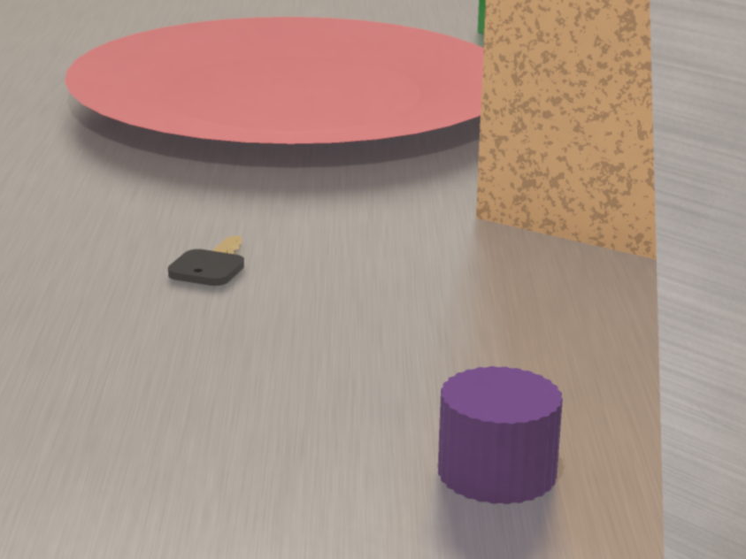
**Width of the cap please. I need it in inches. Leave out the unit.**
1.5

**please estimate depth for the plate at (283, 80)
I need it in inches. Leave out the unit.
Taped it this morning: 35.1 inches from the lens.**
35.1

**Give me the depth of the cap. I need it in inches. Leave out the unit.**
18.5

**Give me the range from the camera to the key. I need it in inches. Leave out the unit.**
25.3

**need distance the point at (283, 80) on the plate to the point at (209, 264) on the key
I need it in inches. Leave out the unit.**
10.6

